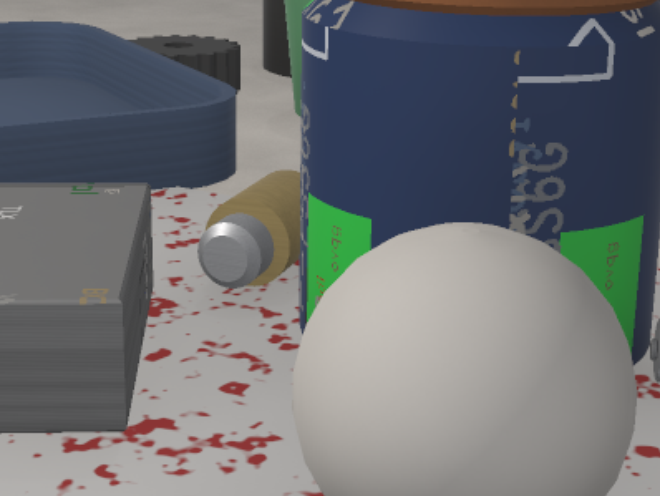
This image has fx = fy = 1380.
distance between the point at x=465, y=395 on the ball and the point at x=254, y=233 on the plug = 151 millimeters
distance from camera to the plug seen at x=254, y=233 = 345 millimeters
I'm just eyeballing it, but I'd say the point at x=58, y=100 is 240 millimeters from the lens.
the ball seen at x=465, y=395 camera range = 201 millimeters
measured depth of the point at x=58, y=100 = 567 millimeters
